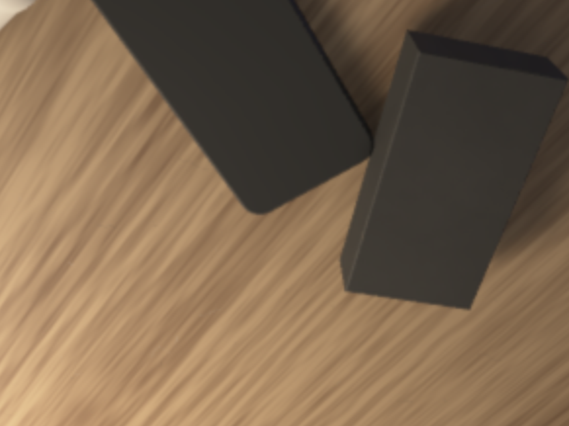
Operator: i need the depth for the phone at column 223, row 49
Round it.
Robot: It's 33 cm away.
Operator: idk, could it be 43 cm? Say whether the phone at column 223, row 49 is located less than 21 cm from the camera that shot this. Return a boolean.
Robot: False
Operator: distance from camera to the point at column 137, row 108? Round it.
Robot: 35 cm or so.
